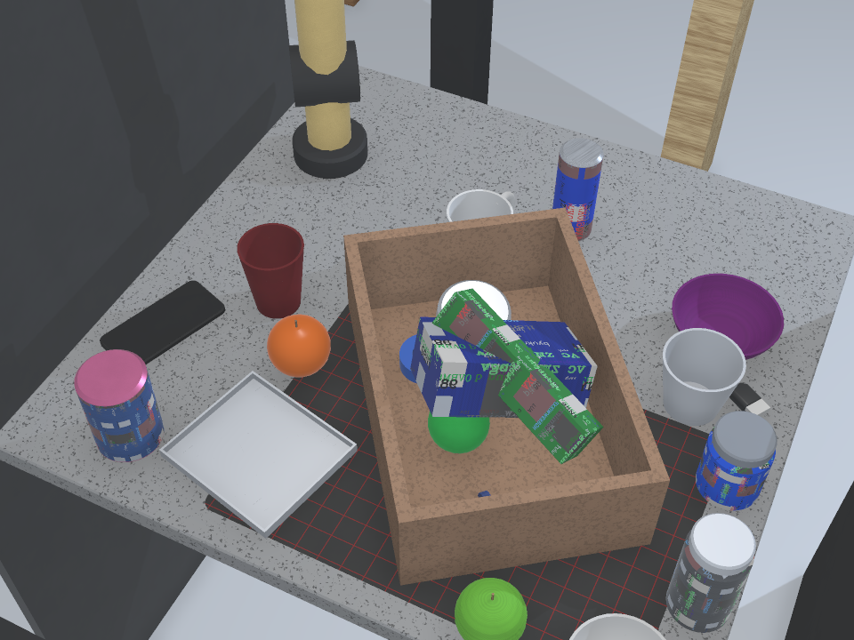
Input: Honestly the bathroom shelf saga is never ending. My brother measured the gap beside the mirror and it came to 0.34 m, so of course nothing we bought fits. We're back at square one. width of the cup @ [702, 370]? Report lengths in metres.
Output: 0.089
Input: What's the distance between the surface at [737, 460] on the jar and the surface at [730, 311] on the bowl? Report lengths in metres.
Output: 0.29
